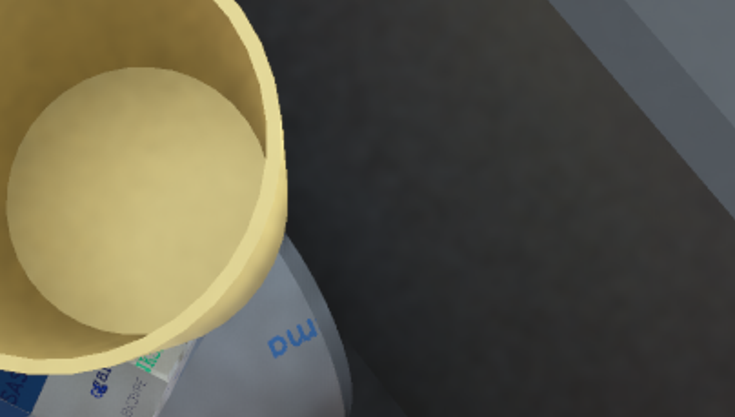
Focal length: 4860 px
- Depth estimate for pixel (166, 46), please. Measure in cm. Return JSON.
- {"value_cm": 102}
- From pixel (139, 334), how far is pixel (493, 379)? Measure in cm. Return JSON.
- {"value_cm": 12}
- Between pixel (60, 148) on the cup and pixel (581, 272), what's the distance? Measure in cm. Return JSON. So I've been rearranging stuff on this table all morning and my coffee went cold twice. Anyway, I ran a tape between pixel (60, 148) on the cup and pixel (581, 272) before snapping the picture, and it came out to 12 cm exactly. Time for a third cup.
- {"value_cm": 12}
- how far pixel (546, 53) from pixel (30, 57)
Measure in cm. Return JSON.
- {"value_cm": 11}
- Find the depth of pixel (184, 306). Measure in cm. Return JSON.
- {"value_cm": 107}
